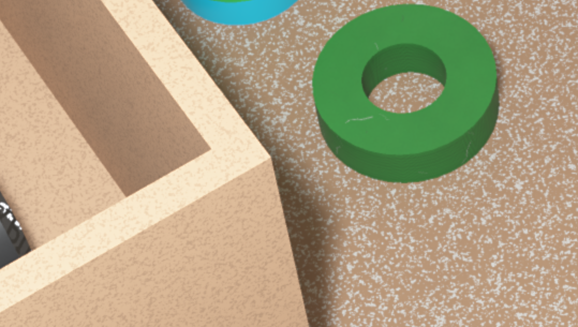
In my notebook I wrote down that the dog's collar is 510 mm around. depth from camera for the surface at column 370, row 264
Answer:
That's 1062 mm.
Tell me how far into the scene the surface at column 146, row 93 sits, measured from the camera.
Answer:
About 942 mm from the camera.
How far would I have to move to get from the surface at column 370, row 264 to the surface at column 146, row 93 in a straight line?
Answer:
About 154 mm, straight-line.
